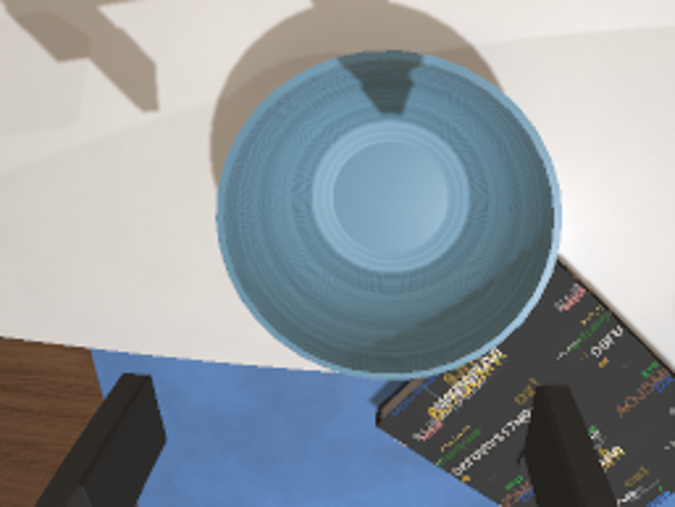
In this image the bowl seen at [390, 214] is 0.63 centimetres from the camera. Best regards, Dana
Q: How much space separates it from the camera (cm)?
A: It looks closer to 23.6 centimetres, so I'd double-check that 0.63 centimetres.
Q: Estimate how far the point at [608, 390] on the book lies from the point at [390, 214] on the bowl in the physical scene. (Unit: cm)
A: 13.5 centimetres
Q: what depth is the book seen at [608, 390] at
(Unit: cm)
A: 24.2 centimetres
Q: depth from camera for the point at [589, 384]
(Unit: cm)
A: 24.2 centimetres
